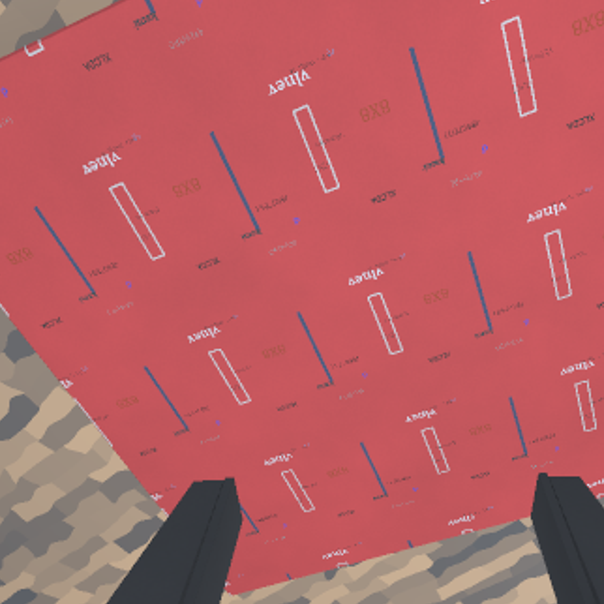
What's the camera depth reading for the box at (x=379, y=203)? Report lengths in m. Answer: approx. 0.18 m
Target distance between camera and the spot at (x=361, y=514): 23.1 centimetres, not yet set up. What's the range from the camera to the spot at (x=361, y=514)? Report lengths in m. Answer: approx. 0.234 m
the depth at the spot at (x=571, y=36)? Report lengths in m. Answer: approx. 0.156 m
